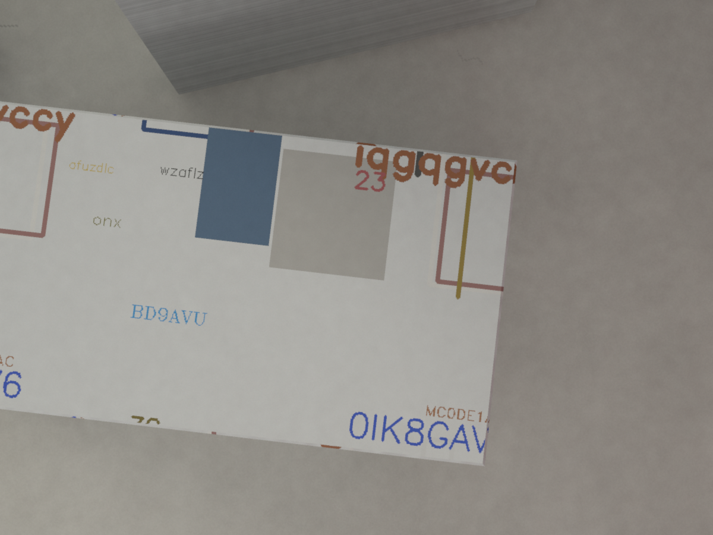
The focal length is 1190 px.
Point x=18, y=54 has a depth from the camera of 46.6 centimeters.
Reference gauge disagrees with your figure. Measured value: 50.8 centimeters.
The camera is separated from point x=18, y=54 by 50.8 centimeters.
